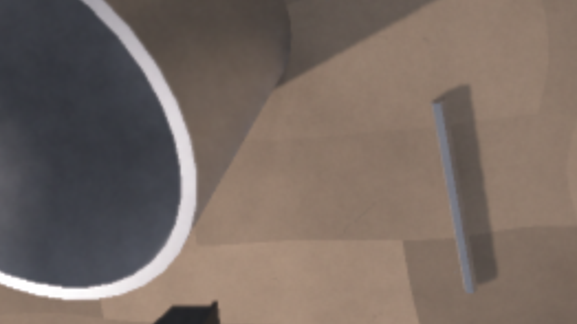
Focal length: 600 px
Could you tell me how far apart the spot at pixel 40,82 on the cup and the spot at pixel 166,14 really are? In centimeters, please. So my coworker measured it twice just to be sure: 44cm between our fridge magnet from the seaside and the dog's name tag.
7.5cm.
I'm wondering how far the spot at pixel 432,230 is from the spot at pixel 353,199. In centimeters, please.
2.9cm.
